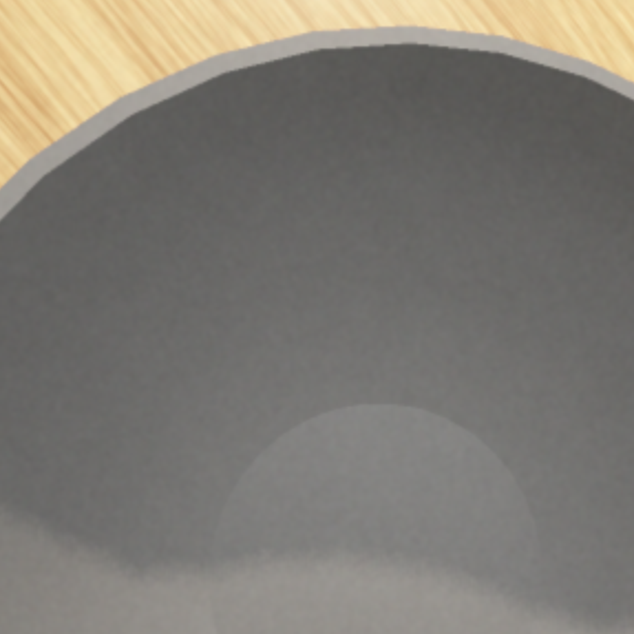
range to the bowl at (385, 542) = 0.207 m
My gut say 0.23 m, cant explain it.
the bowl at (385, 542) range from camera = 0.207 m
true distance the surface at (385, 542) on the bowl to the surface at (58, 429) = 0.072 m
